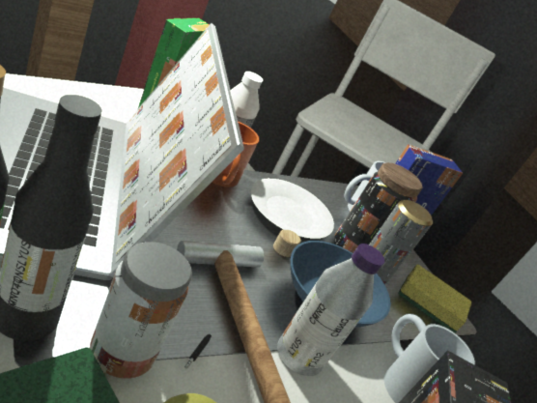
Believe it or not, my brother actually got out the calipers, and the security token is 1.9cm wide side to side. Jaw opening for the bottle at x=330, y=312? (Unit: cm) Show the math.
Depth: about 54.1 cm
Opposite edges: (311, 292), (355, 325)
Span in pixels = sqrt((355 - 311)^2 + (325 - 292)^2) = 55 px
Focal length: about 520 px
Real span = depth * span in pixels / focal length = 54.1 * 55 / 520 = 5.7 cm
